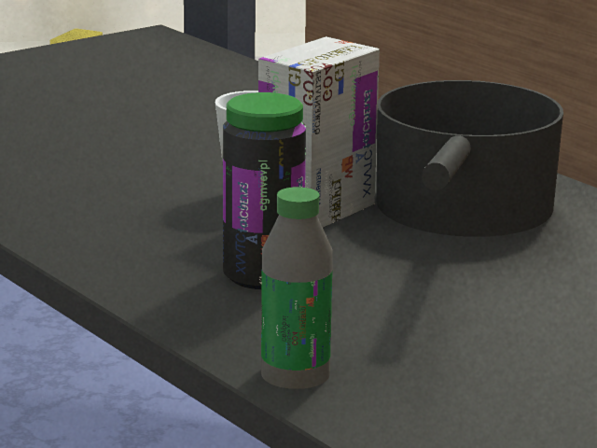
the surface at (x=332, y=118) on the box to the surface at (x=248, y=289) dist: 19.3 cm
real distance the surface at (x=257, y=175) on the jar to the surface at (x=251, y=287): 9.9 cm
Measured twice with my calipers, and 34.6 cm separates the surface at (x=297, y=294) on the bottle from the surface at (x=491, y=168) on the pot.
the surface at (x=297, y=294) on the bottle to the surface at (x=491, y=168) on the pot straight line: 34.6 cm
